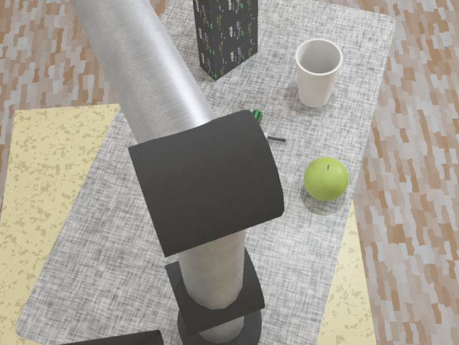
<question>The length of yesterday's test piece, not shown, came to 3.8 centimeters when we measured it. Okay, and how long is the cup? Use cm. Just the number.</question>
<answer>10.3</answer>
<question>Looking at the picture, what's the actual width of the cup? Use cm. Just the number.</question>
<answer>5.9</answer>
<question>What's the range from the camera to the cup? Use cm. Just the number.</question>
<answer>99.6</answer>
